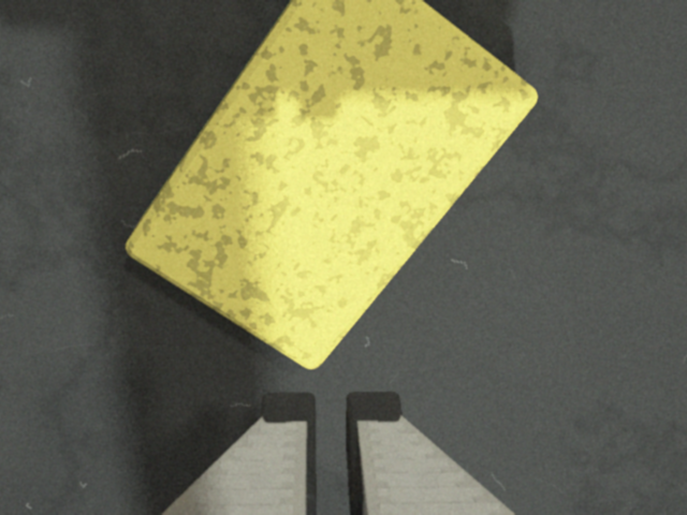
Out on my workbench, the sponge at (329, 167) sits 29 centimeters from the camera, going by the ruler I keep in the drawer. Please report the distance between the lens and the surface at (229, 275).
30.4 centimeters.
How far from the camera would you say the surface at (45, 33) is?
30.6 centimeters.
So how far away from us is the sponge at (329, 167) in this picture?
29 centimeters.
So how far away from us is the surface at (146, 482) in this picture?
37.8 centimeters.
